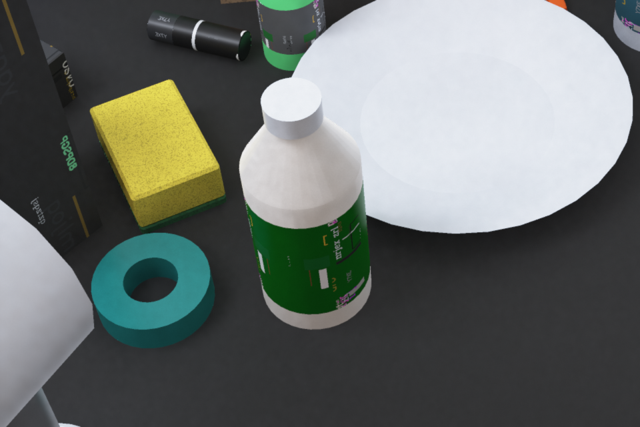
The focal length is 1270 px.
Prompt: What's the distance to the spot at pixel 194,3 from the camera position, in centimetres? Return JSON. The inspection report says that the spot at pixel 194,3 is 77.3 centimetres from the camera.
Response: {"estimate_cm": 77.3}

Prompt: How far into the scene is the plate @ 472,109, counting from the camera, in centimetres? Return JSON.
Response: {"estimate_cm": 69.3}

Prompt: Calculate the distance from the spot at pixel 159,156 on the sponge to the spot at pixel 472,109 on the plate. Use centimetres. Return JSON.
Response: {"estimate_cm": 17.3}

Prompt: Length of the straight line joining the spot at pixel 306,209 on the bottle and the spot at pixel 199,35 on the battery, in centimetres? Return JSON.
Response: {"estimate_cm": 22.1}

